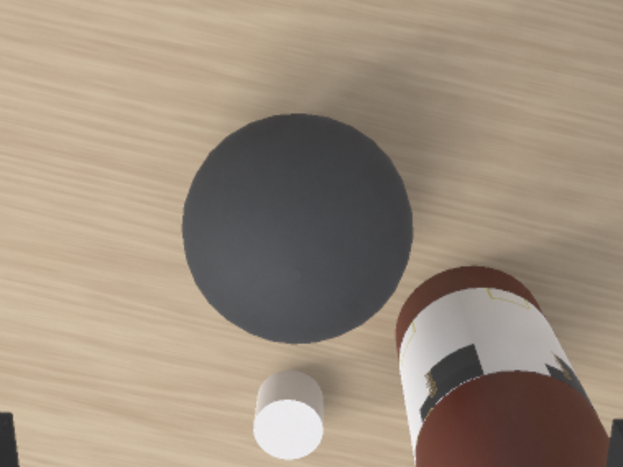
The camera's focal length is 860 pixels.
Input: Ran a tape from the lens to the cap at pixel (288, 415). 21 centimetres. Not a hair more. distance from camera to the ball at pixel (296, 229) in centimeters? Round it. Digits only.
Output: 16
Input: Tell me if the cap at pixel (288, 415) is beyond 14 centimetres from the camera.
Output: Yep
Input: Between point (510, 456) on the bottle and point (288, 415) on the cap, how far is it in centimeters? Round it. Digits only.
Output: 7
